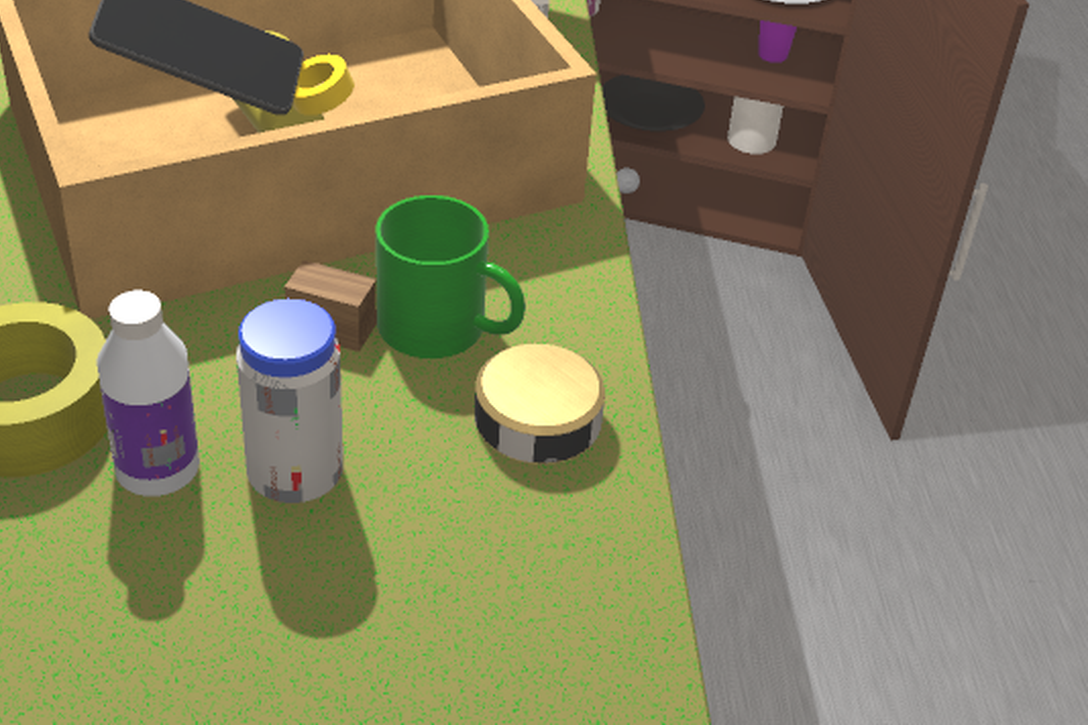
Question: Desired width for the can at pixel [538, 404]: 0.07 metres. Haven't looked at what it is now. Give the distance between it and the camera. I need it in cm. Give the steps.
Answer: Actual size ≈ 8.2 cm
Endpoints: (475, 404), (602, 404)
Size in pixels = 602 - 475 = 127 px
Focal length ≈ 1520 px
Depth = focal length * actual size / size in pixels = 1520 * 8.2 / 127 = 98.1 cm
